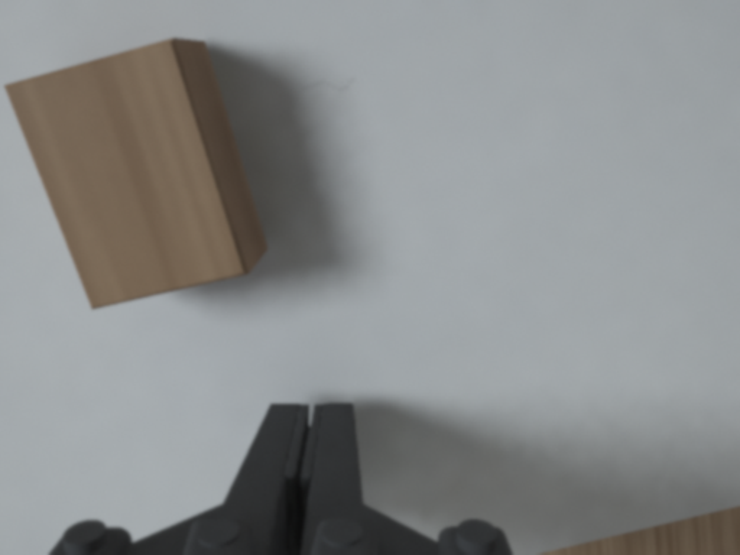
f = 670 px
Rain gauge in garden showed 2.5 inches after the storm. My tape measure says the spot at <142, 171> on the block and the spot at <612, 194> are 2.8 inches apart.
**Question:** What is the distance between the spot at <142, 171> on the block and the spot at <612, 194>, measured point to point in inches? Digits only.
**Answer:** 2.8

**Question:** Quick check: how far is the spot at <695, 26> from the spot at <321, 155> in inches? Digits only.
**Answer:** 2.3

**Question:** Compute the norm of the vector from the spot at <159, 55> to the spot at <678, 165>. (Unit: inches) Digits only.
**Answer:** 3.1

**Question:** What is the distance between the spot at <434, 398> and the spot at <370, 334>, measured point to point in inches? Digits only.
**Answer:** 0.6

